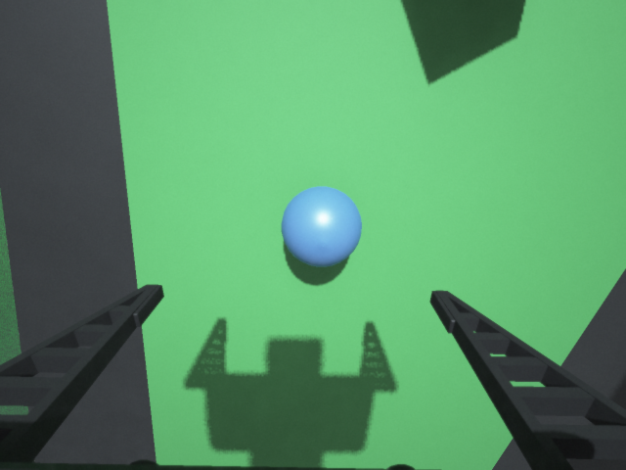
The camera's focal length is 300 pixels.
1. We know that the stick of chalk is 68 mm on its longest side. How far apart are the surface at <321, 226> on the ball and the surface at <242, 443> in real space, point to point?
about 244 mm
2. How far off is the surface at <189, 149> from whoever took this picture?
about 165 mm
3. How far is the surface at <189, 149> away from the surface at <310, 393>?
about 207 mm
